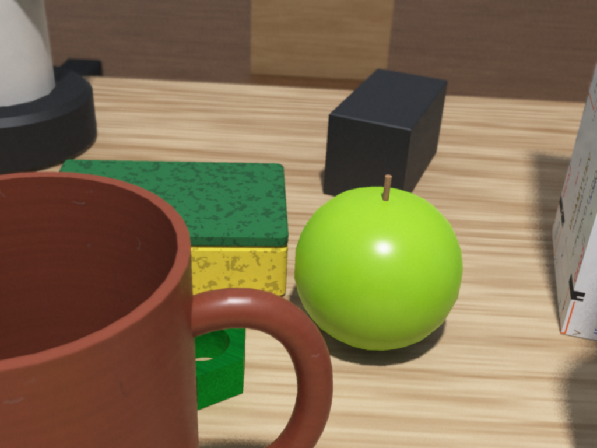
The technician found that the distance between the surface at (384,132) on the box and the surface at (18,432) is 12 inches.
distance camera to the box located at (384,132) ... 16.4 inches
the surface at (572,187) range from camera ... 14.9 inches
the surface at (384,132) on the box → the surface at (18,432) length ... 12 inches
